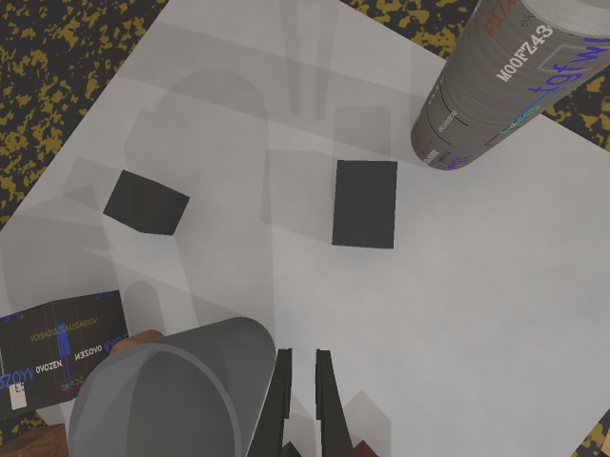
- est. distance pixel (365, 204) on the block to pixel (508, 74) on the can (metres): 0.098
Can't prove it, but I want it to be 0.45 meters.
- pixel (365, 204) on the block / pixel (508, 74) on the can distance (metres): 0.098
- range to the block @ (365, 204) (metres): 0.181
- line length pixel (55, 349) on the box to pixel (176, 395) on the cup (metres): 0.086
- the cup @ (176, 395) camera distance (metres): 0.176
